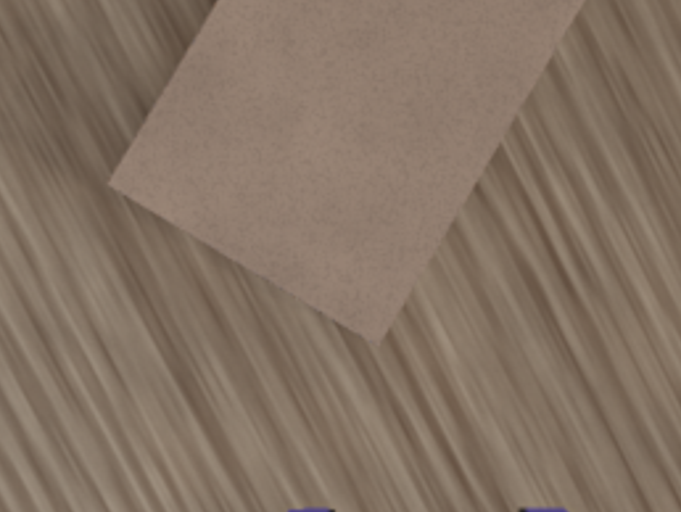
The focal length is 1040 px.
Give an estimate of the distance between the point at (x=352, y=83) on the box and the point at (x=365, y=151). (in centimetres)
2.5
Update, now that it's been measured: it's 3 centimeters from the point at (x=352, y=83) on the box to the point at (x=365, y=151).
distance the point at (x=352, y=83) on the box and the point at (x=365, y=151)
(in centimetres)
3
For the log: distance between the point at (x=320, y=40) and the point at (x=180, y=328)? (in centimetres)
14.7
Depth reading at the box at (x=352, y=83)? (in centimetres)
45
